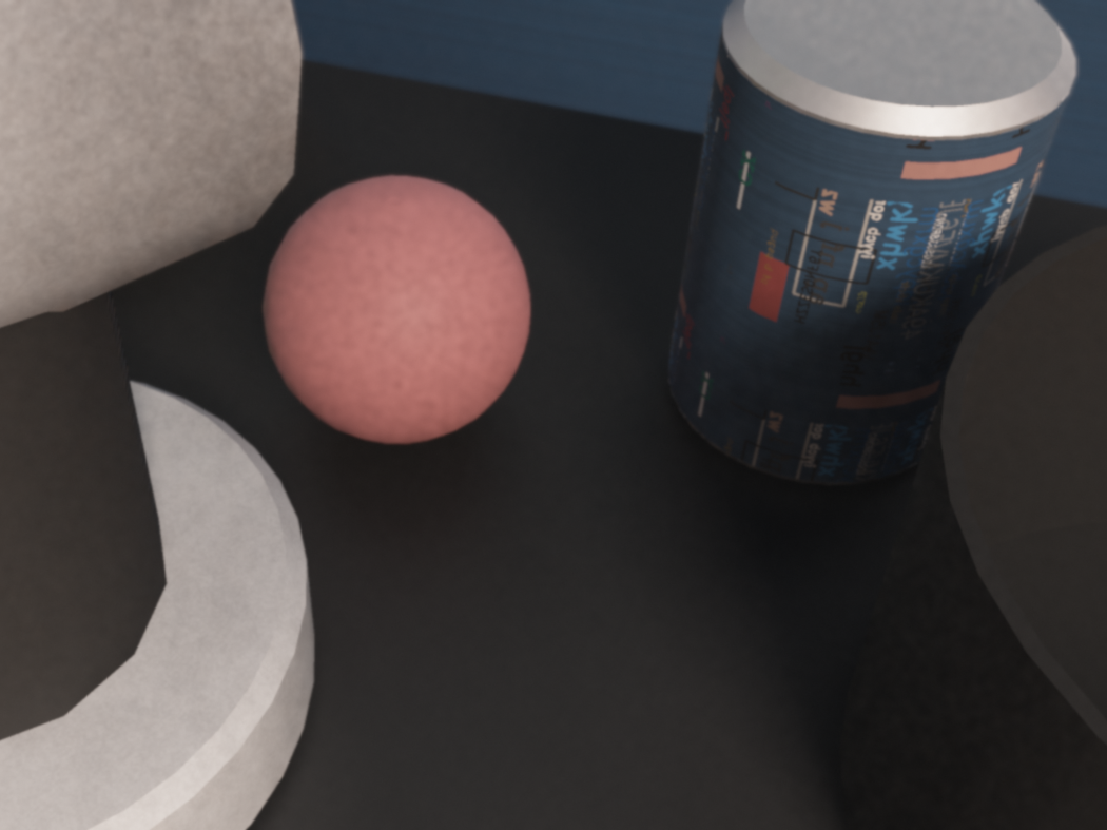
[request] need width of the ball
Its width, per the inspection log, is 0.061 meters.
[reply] 0.061 meters wide.
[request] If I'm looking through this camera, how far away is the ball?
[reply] It's 0.303 meters away.
